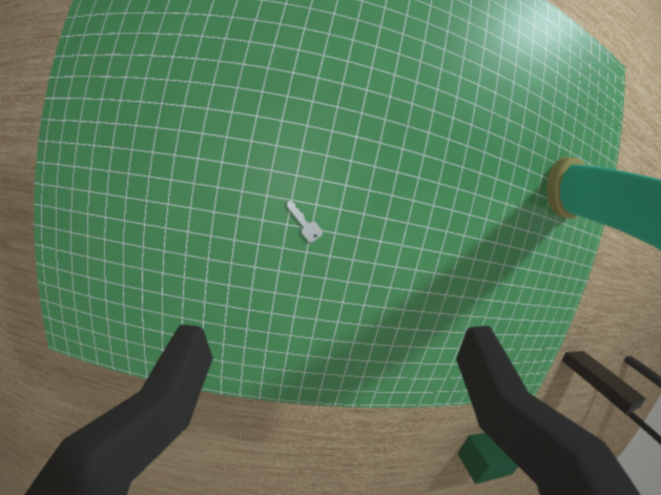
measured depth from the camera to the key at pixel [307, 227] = 34.4 centimetres
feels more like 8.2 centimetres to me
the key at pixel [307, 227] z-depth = 34.4 centimetres
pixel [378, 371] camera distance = 41.4 centimetres
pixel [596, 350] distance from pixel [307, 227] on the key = 207.7 centimetres
